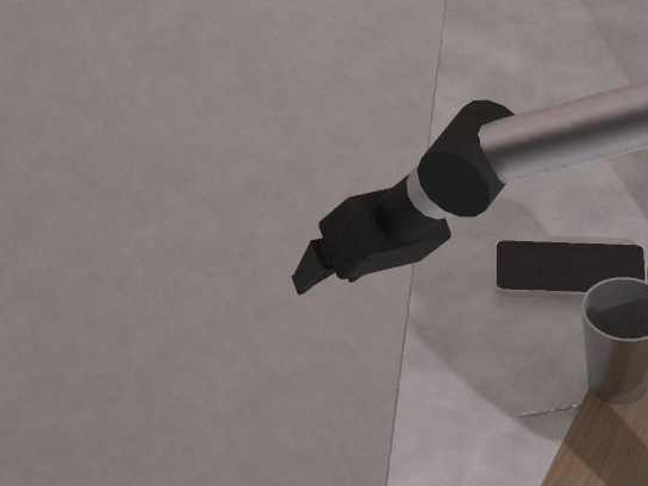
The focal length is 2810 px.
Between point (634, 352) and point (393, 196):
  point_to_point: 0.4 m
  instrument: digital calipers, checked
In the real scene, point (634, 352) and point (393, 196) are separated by 0.4 m, point to point.
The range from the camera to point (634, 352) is 3.1 m.
